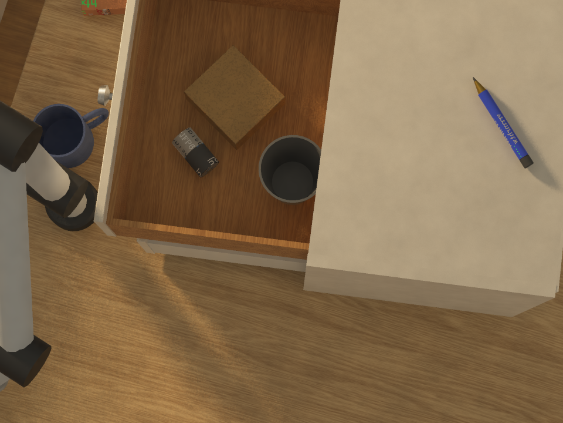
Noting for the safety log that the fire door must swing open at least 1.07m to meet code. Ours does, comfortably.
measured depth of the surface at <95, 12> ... 2.06m.
